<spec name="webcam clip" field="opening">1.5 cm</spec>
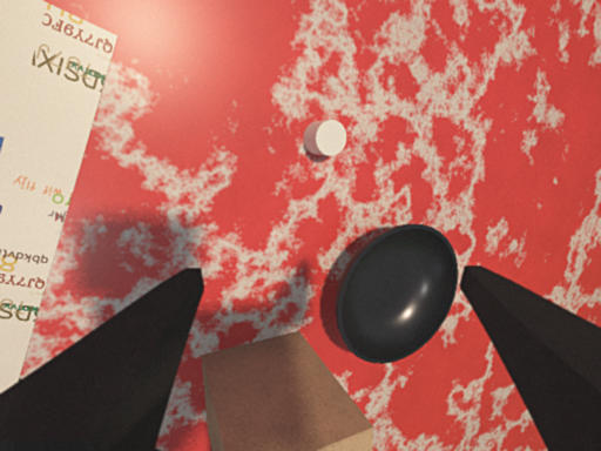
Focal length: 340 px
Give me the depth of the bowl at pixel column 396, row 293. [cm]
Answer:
The depth is 26.9 cm.
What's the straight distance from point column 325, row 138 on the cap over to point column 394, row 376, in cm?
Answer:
I get 22.3 cm.
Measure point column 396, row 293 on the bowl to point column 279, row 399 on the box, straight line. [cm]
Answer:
Close to 13.1 cm.
